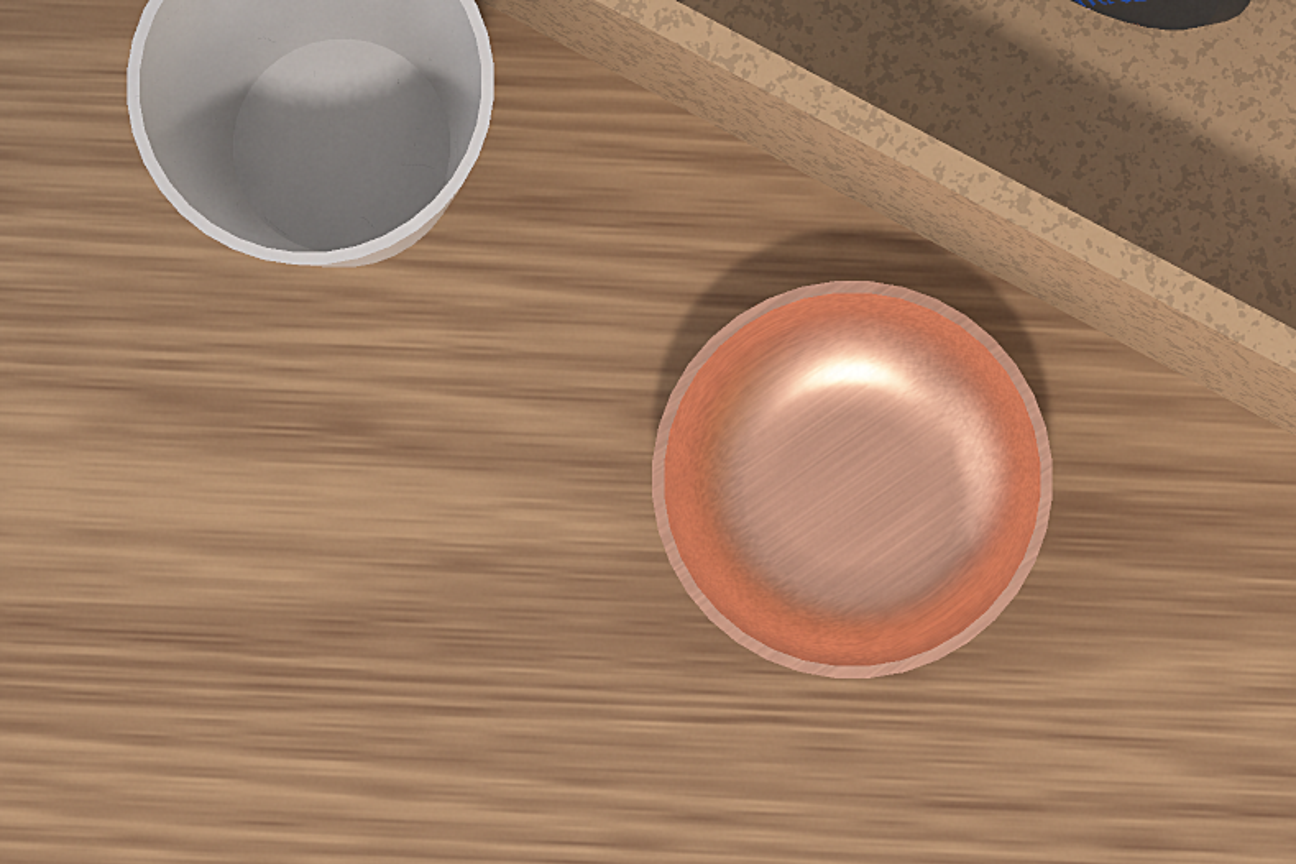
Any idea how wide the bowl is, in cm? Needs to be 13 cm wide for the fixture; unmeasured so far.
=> My estimate is 10 cm.
